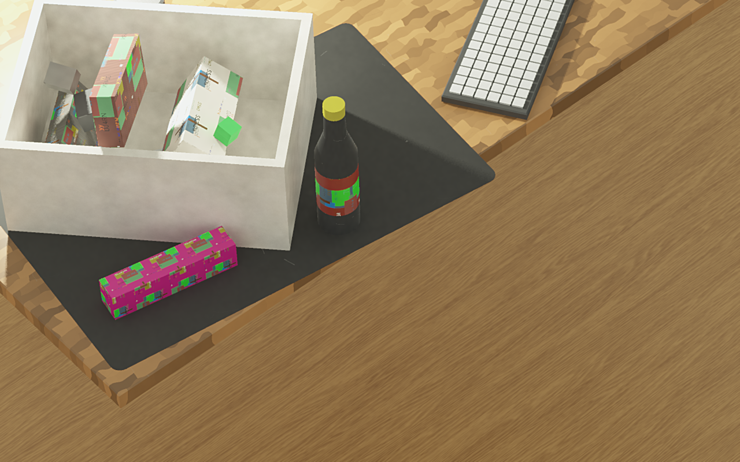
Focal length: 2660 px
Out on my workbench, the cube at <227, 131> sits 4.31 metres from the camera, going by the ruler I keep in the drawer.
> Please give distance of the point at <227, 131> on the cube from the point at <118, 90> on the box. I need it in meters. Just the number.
0.19
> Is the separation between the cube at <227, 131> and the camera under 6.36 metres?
Yes.
